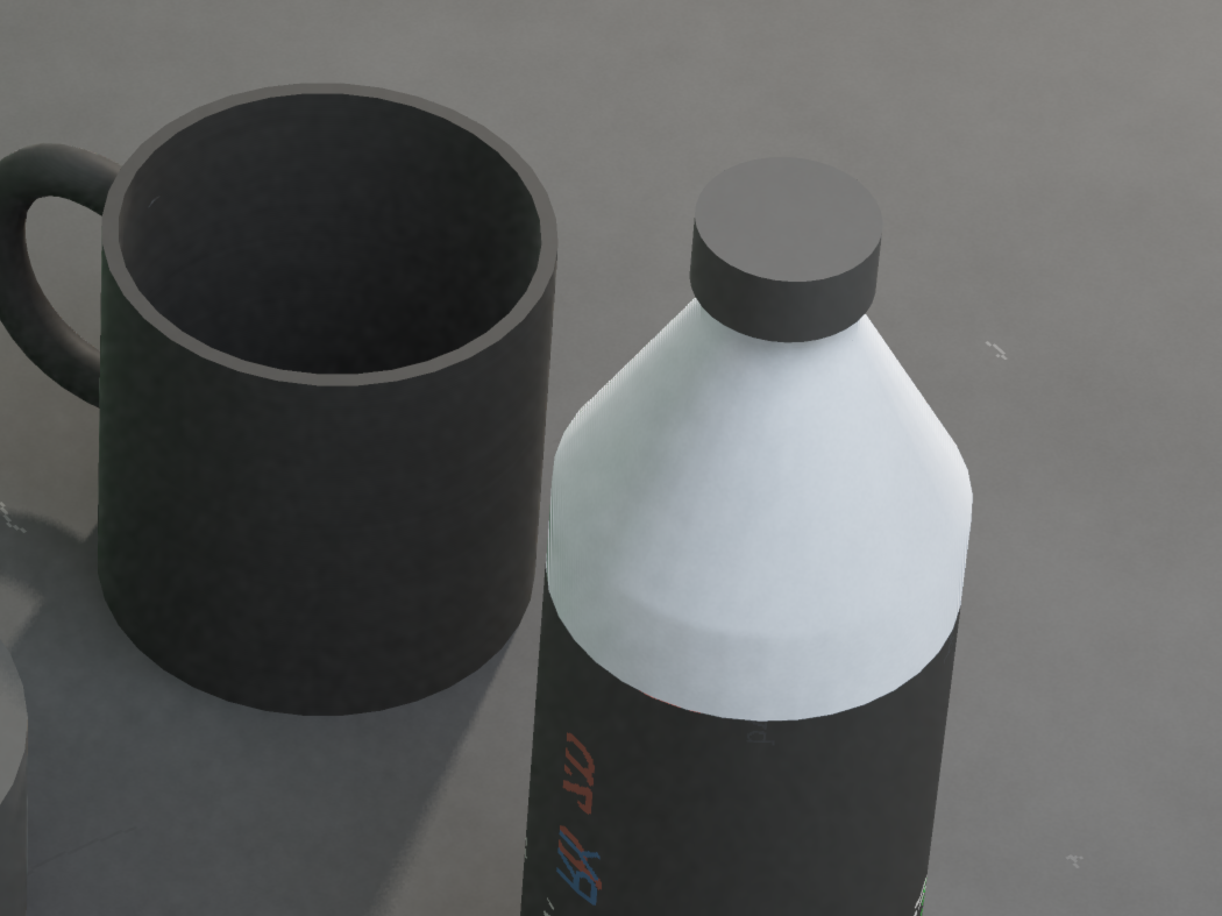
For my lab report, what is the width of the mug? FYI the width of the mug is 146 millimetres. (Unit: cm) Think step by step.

Actual size = 14.6 cm (from the question)
Answer: 14.6 cm
